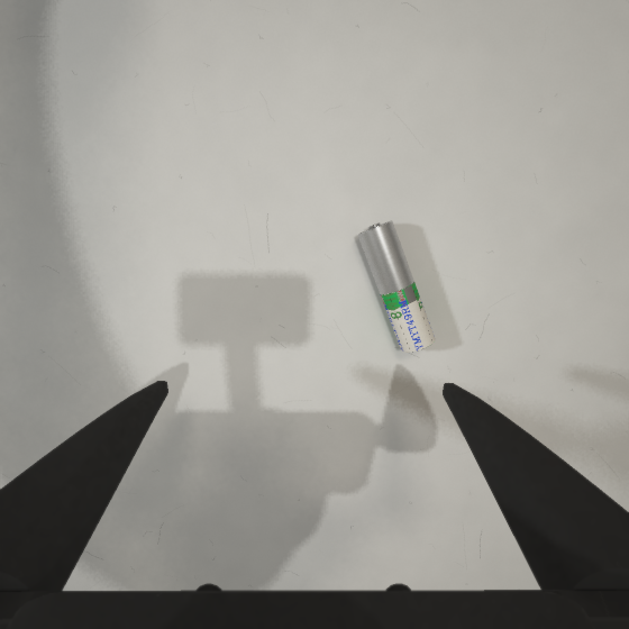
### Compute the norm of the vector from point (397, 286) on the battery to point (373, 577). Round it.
18 centimeters

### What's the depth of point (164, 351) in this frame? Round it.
22 centimeters

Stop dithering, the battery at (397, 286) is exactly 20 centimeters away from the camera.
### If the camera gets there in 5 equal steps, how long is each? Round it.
4 centimeters

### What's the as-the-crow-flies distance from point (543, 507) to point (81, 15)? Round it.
27 centimeters

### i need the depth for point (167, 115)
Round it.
20 centimeters

